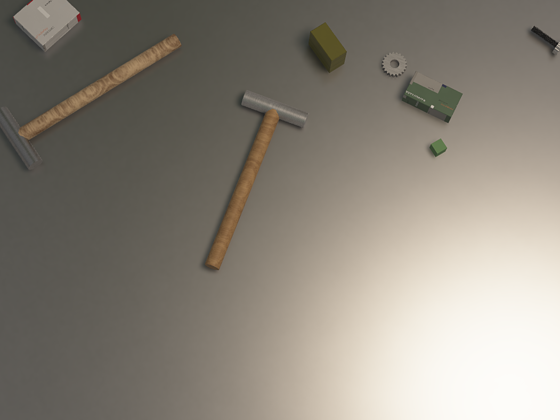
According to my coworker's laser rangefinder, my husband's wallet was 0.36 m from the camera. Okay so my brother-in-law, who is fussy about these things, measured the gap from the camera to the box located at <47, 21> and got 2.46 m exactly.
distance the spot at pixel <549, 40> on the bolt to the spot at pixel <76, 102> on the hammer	0.89 m
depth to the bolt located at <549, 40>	2.5 m
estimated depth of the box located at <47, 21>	2.46 m
